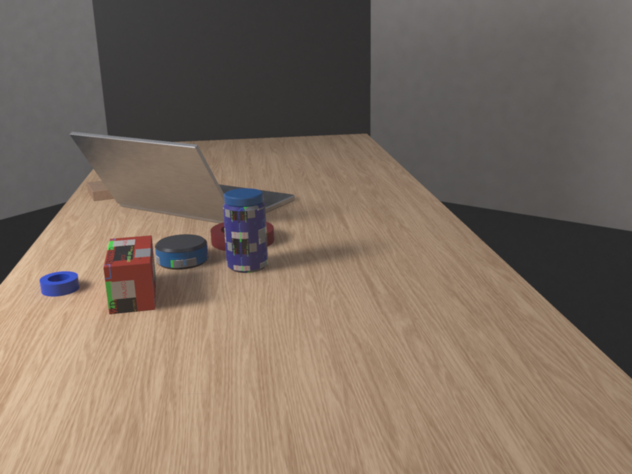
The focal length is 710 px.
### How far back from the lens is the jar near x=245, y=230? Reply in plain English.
Estimated at 108.9 centimeters.

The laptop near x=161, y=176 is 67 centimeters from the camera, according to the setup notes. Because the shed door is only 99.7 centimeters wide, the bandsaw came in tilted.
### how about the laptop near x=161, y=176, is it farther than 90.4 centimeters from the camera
No.

